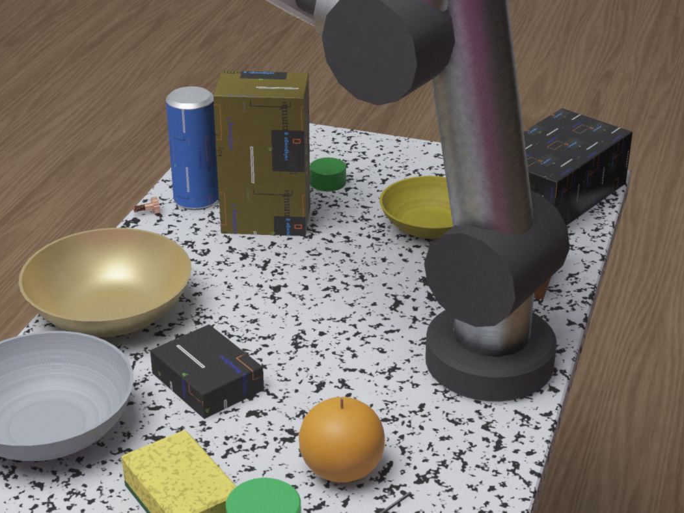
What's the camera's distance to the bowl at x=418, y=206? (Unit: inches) Around 58.9 inches
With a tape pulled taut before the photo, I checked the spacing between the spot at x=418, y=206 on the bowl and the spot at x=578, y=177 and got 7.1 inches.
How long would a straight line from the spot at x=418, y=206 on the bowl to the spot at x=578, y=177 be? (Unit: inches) 7.1 inches
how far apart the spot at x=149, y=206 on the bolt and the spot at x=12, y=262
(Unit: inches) Around 49.4 inches
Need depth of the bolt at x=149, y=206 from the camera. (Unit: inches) Around 58.3 inches
